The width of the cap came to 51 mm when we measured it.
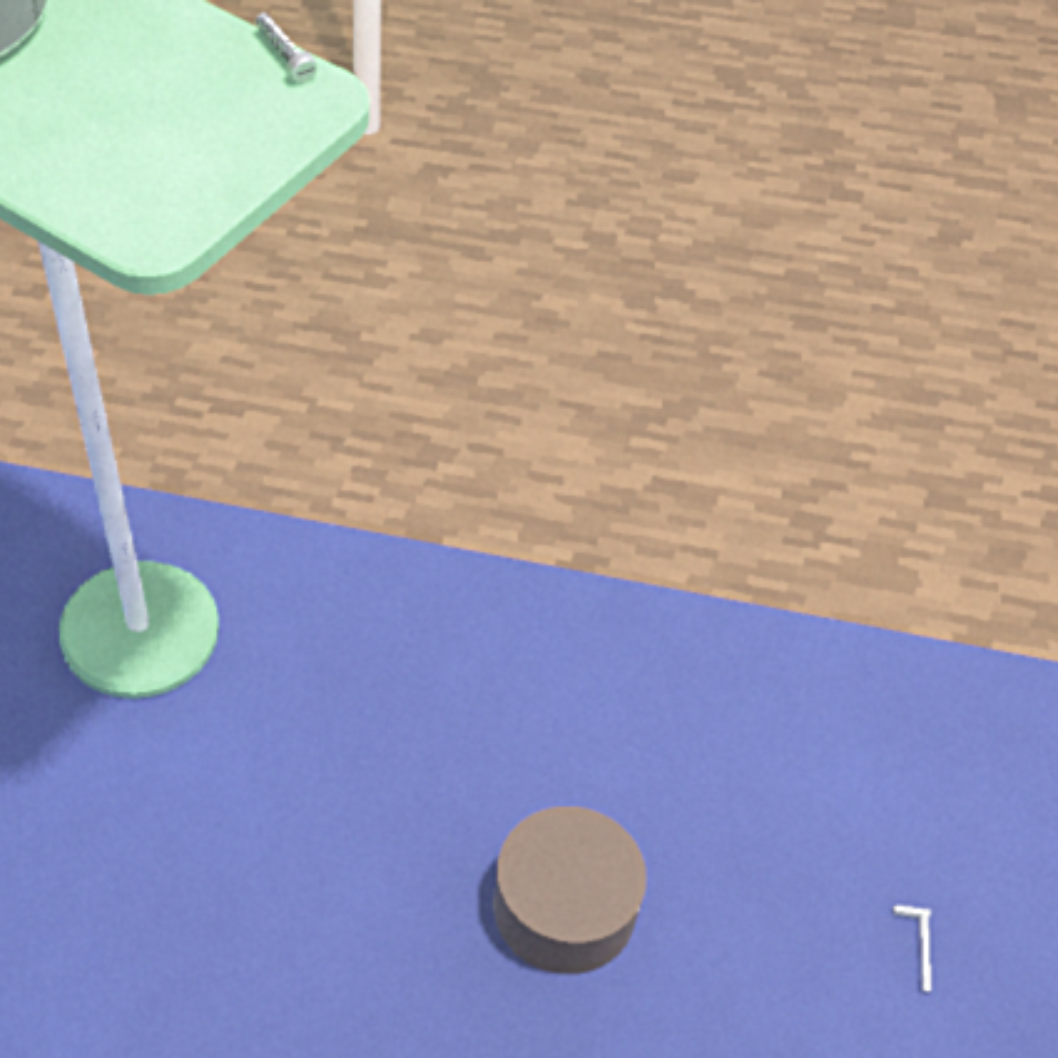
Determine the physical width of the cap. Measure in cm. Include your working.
Actual span ≈ 5.1 cm (your figure)
There's nothing to calculate: the width is 5.1 cm.
